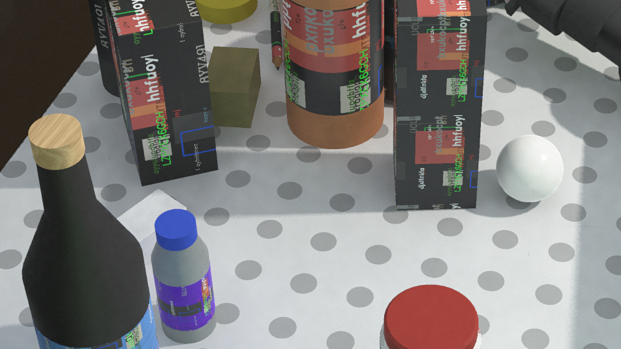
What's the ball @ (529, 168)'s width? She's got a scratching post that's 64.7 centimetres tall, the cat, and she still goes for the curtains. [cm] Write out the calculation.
Depth ≈ 116.9 cm
Opposite edges: (495, 168), (563, 168)
Size in the image = 563 − 495 = 68 px
Focal length ≈ 1400 px
Real size = depth × size in the image ÷ focal length = 116.9 × 68 ÷ 1400 = 5.7 cm
